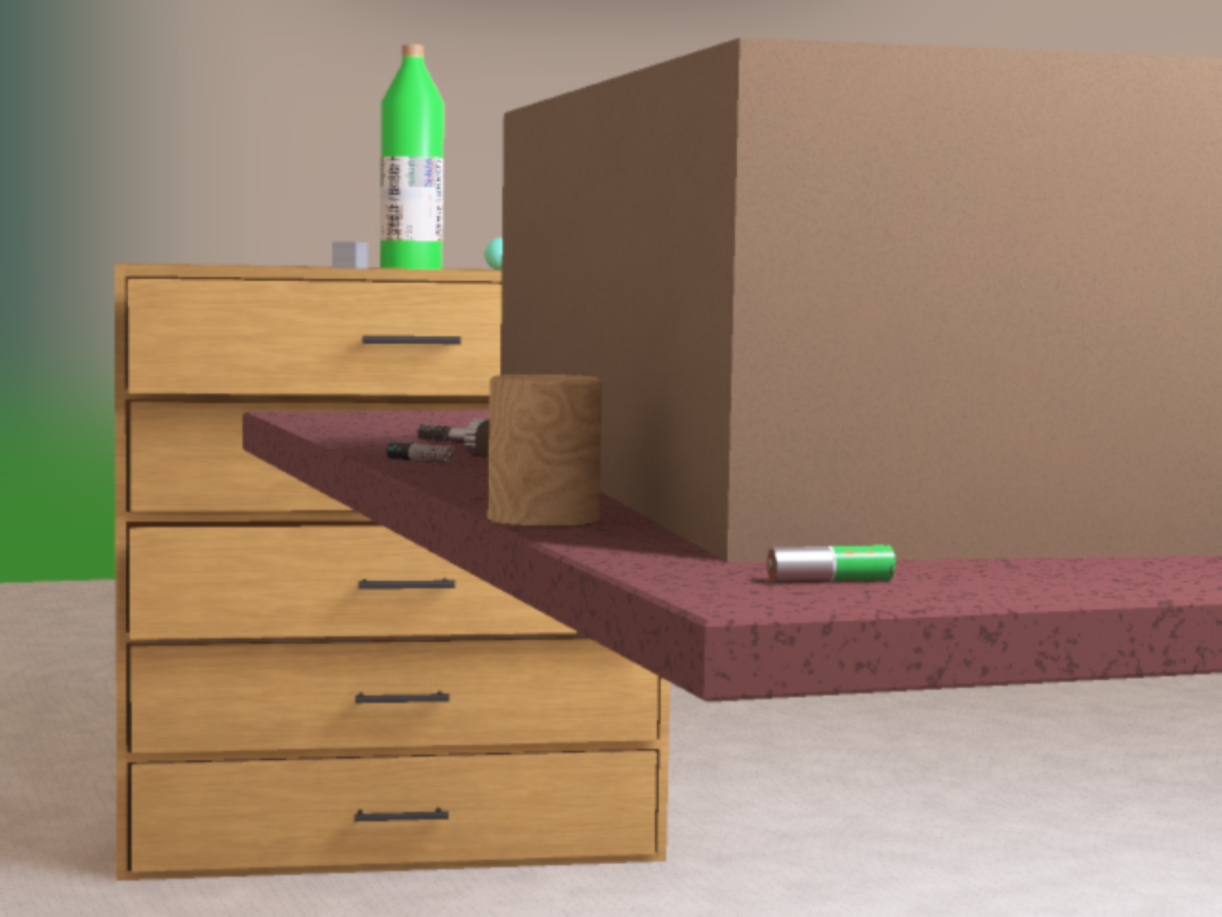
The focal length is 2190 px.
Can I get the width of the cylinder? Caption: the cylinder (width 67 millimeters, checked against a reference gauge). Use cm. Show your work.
Real size ~ 6.7 cm (given)
So the width is 6.7 cm.
